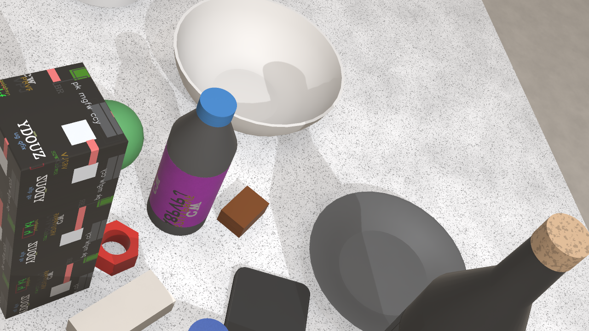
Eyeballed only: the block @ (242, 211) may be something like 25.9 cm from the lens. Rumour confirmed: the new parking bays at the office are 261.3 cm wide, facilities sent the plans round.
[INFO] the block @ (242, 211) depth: 74.6 cm
